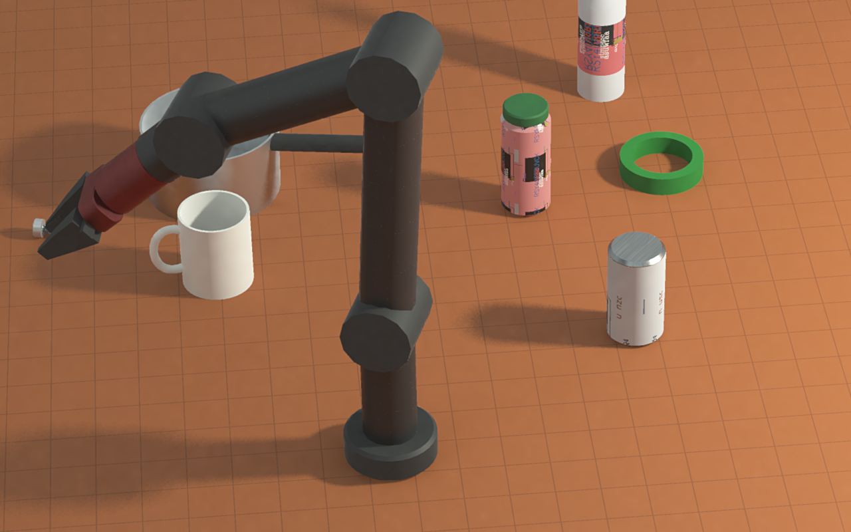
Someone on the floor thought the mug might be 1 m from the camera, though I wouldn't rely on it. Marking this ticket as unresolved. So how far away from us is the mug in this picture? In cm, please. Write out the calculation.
True size ≈ 11.9 cm
Edges: (149, 249), (251, 242)
Size in pixels = √((251 - 149)² + (249 - 242)²) = 102 px
Focal length ≈ 3300 px
Depth = focal length × true size / size in pixels = 3300 × 11.9 / 102 = 385.0 cm
